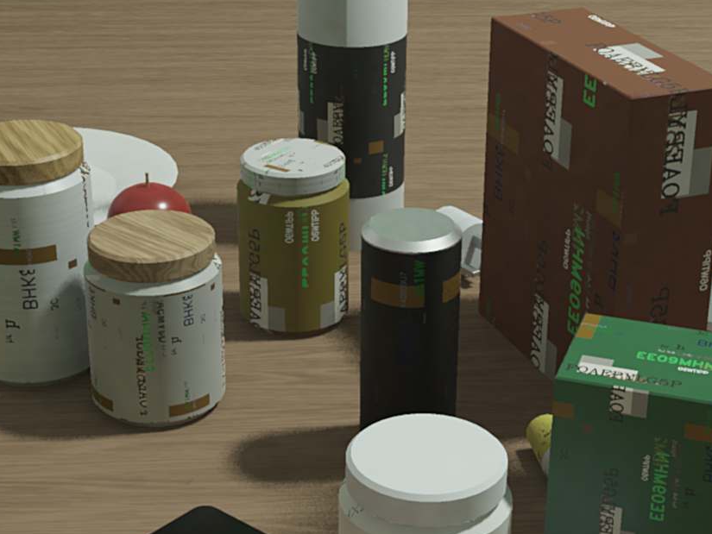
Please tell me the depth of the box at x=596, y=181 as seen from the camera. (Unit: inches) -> 33.7
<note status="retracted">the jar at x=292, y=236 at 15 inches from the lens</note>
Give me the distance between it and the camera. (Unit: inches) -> 37.8
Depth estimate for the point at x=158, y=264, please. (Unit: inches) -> 33.4
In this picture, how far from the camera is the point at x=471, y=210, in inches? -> 46.6
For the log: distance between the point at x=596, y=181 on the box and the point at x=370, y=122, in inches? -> 10.2
